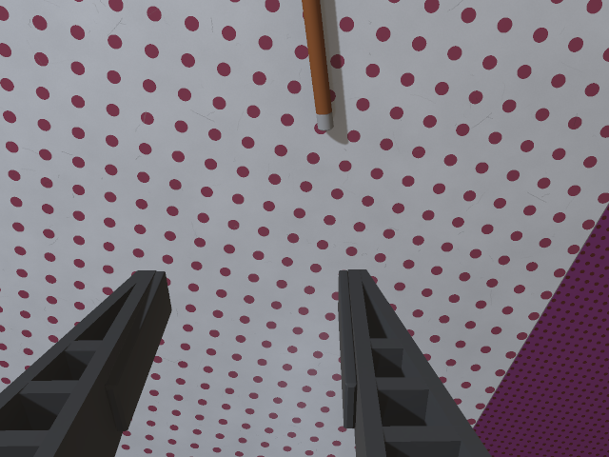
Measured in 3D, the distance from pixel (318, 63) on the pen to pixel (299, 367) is 10.9 inches.
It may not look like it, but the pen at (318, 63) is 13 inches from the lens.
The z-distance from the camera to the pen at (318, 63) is 13 inches.
